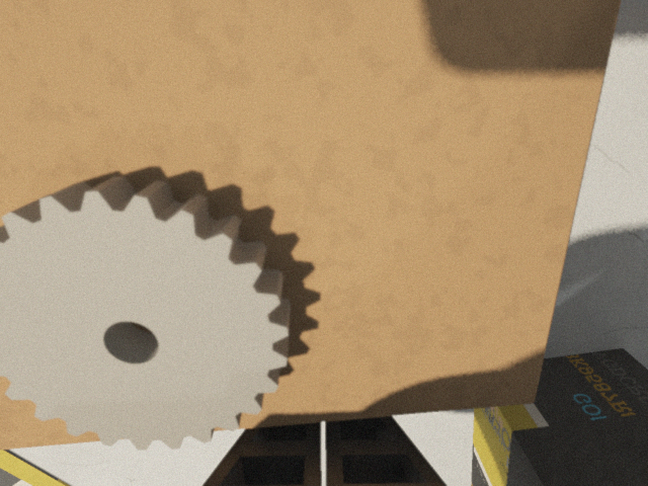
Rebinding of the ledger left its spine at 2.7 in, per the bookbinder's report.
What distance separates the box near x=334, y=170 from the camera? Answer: 2.2 in
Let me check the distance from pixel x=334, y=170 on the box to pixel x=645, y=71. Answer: 3.4 in
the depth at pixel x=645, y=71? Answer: 3.5 in
